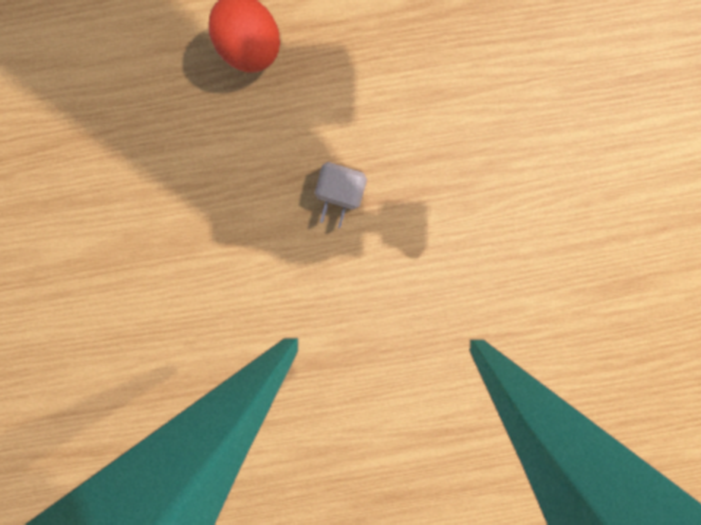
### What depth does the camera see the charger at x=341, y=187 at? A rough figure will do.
24 cm

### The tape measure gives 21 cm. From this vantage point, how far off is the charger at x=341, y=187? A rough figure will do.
21 cm

